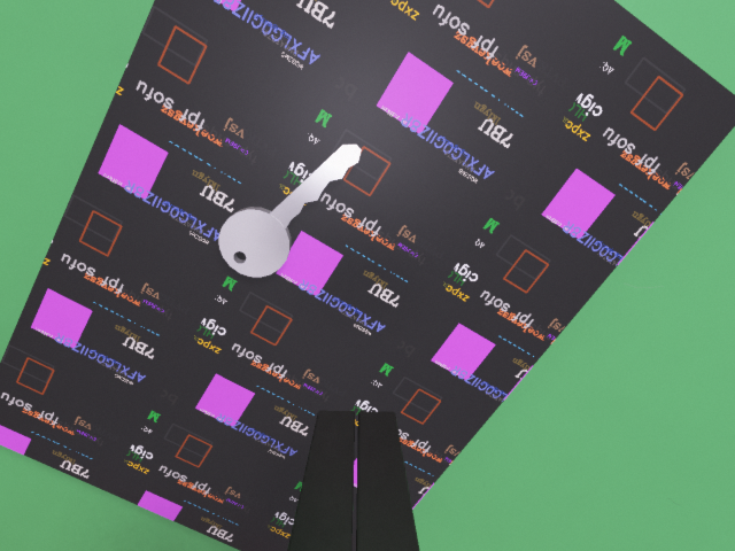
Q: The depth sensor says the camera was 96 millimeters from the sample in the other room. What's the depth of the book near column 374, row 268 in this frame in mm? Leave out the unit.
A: 166
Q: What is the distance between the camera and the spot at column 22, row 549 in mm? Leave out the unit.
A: 228
